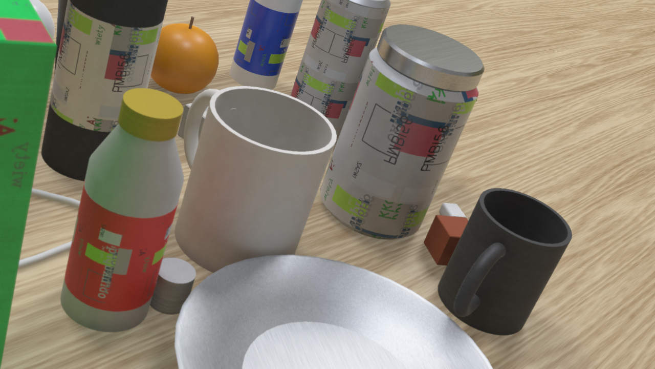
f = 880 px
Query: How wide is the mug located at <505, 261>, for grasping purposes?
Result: 6.3 centimetres
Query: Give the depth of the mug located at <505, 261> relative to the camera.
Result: 56.5 centimetres
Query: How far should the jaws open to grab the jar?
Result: 7.9 centimetres
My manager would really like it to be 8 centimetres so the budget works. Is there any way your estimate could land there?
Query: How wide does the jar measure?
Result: 7.9 centimetres
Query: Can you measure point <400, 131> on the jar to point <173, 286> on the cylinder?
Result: 19.4 centimetres
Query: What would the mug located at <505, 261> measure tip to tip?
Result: 9.9 centimetres
